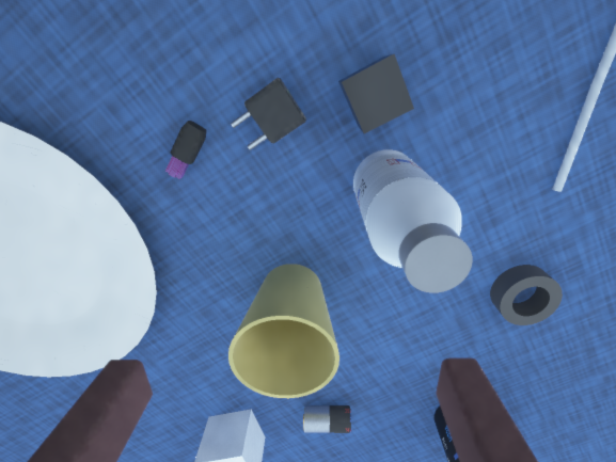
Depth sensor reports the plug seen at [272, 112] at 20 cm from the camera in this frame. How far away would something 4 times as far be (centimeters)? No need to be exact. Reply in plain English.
It works out to 80 cm.
